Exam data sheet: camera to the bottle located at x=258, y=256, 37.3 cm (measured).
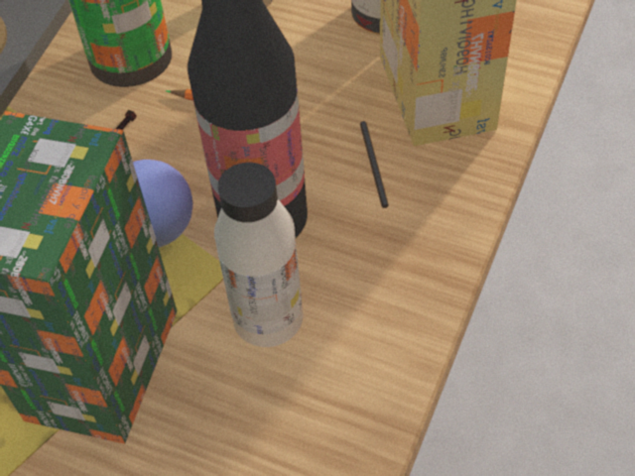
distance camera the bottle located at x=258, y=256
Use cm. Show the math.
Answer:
Distance = 37.3 cm (given)
There's nothing to calculate: the depth is 37.3 cm.
